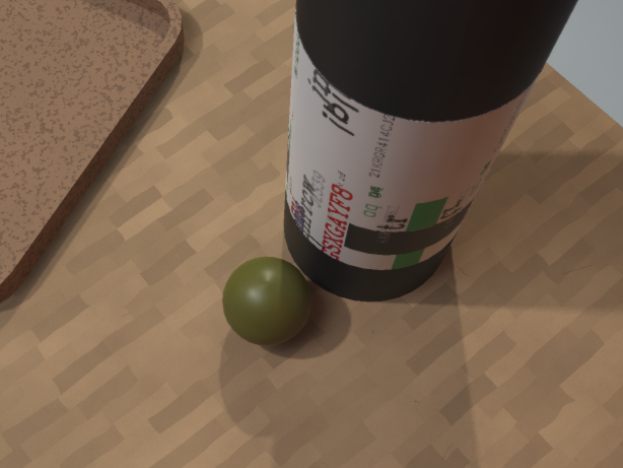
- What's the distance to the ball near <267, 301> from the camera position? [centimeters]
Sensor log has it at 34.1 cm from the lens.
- 34.1 cm.
